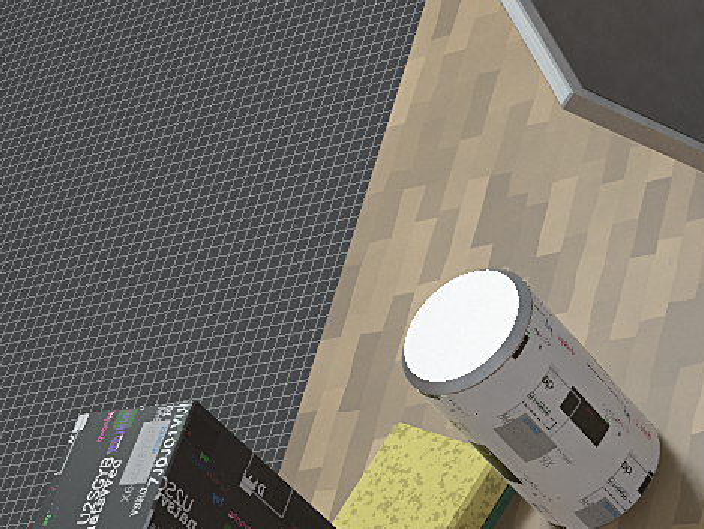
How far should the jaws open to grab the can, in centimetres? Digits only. 6.4
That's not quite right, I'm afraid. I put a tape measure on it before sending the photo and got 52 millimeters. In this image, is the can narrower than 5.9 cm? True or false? true
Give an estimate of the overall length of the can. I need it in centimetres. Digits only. 10.7
